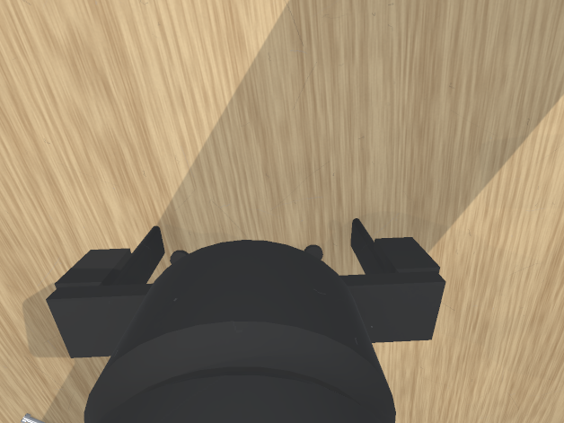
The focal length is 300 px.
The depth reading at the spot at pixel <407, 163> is 12 cm.
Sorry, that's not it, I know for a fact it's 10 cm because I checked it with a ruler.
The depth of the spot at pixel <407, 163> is 10 cm.
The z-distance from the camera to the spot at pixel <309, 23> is 8 cm.
